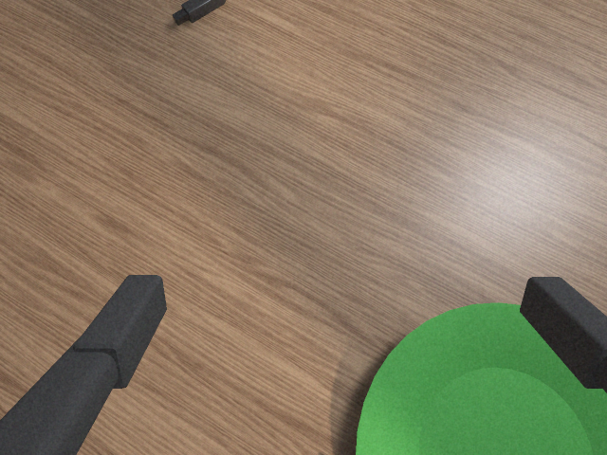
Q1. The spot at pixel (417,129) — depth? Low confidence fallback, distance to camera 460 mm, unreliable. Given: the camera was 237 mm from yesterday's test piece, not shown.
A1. 335 mm

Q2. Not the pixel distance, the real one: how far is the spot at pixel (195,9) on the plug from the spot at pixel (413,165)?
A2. 239 mm

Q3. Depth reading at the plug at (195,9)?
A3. 359 mm

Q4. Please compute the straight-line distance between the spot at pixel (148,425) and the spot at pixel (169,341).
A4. 55 mm

